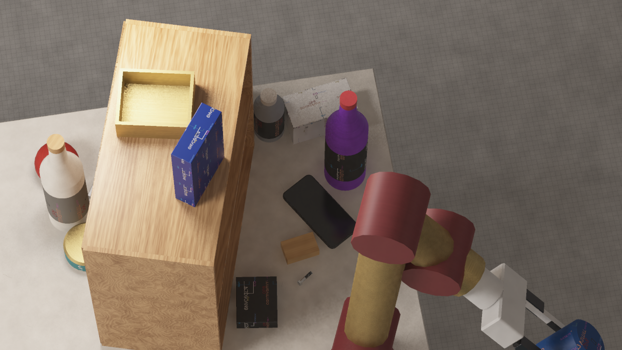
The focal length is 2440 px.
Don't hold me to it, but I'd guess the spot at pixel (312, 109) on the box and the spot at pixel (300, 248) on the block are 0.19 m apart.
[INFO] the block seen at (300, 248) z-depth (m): 4.36
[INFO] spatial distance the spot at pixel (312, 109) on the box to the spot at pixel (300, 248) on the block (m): 0.26
